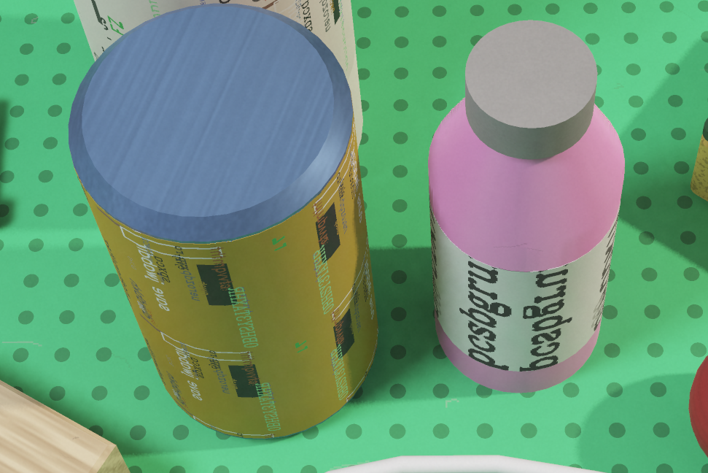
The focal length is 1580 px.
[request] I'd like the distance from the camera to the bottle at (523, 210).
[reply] Around 0.374 m.
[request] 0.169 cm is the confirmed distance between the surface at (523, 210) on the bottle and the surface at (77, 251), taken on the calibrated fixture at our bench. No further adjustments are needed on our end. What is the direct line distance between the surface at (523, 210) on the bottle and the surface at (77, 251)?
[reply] I think there's been a mix-up: it looks like 0.169 m, not 0.169 cm.
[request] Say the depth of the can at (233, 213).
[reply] Around 0.348 m.
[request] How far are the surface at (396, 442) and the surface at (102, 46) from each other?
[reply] Around 0.137 m.
